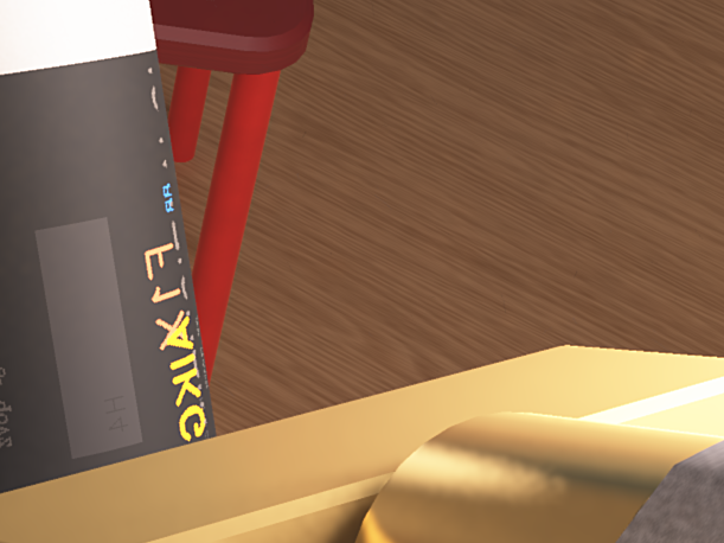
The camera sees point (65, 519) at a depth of 304 mm.
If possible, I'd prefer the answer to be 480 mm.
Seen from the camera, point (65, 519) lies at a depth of 304 mm.
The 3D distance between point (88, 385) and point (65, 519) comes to 87 mm.
